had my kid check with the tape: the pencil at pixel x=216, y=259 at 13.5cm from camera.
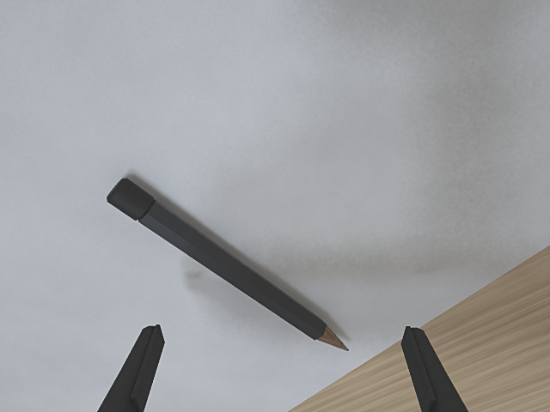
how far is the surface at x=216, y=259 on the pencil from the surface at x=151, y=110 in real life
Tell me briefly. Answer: Straight line: 5.7cm.
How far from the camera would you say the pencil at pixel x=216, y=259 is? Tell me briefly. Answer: It's 13.5cm.
